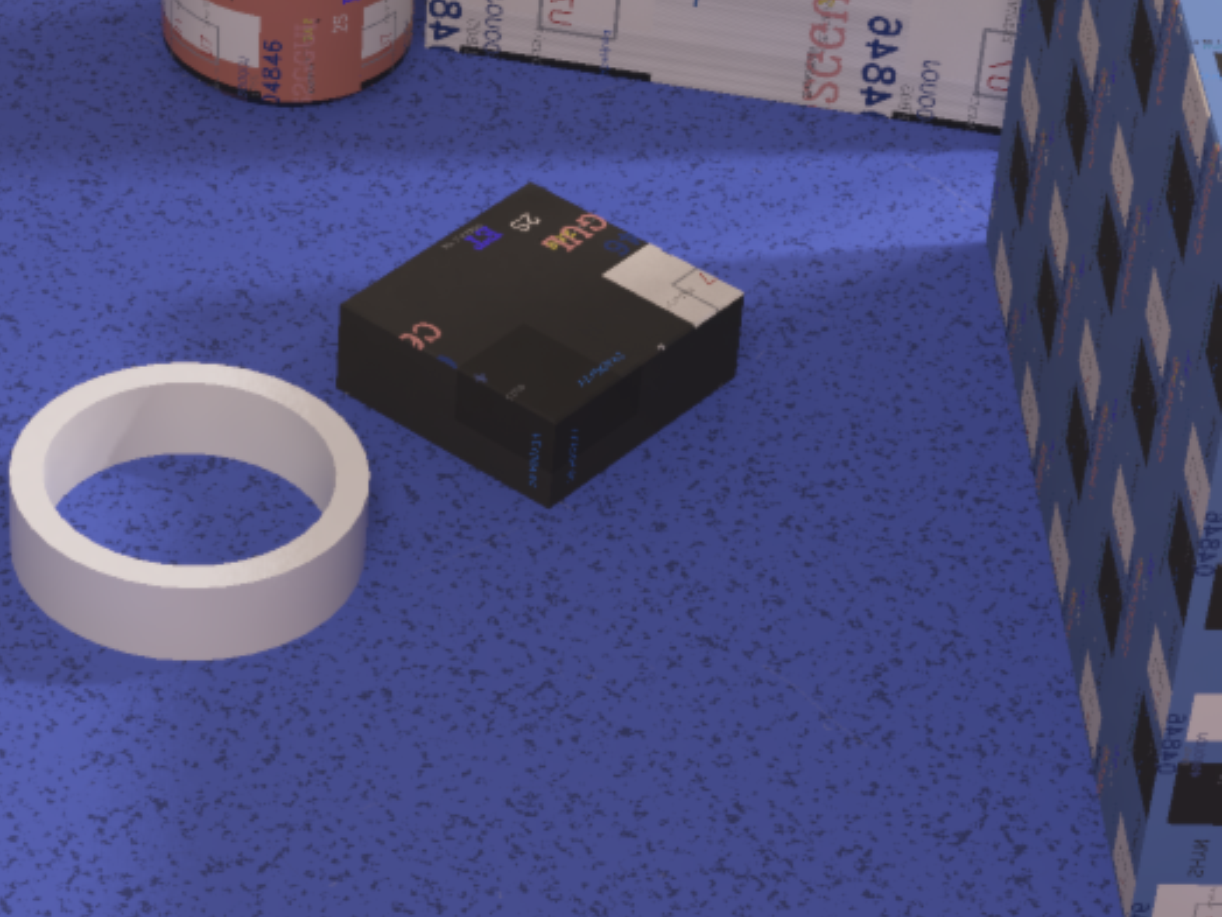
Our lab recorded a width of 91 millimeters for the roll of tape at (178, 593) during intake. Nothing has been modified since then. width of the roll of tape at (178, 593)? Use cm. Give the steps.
True size = 9.1 cm (as stated)
So the width is 9.1 cm.
